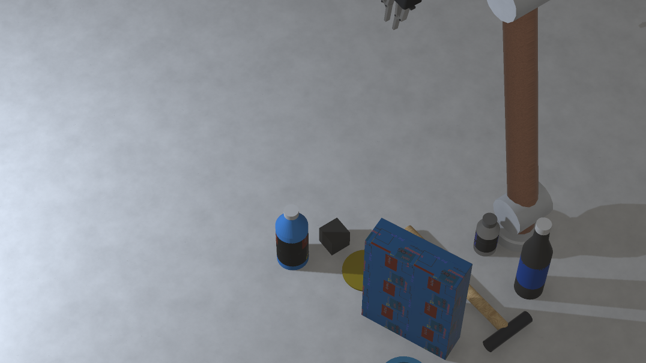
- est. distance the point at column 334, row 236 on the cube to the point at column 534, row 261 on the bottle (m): 0.42
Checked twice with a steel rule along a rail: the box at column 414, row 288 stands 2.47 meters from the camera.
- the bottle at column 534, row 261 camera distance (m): 2.58
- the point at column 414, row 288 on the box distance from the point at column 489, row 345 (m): 0.24
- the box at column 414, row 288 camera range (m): 2.47
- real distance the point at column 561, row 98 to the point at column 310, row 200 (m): 0.65
